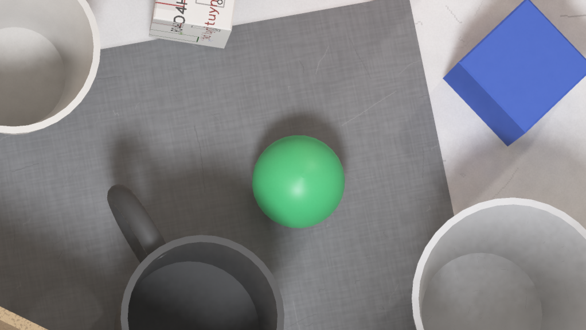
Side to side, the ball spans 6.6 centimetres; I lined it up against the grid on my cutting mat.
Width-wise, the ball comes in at 6.6 centimetres.
